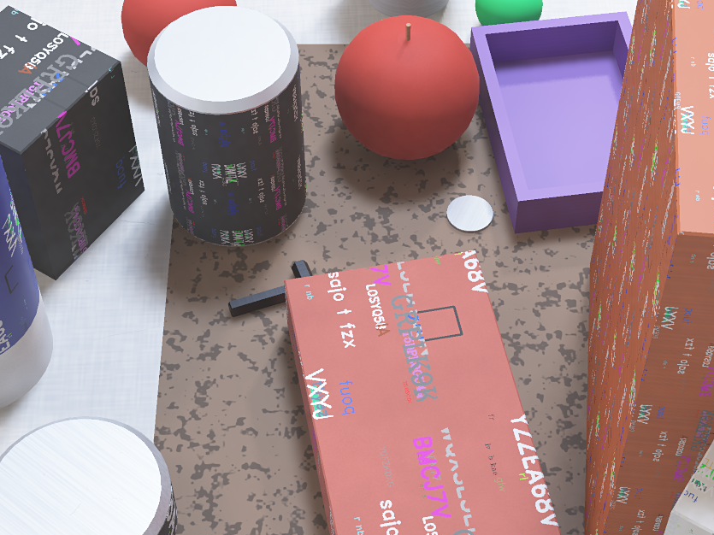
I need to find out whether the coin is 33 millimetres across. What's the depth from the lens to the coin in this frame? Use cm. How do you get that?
Physical size ~ 2.5 cm
Edges: (446, 214), (492, 214)
Size in the image = 492 - 446 = 46 px
Focal length ~ 1530 px
Distance = focal length * physical size / size in the image = 1530 * 2.5 / 46 = 83.2 cm
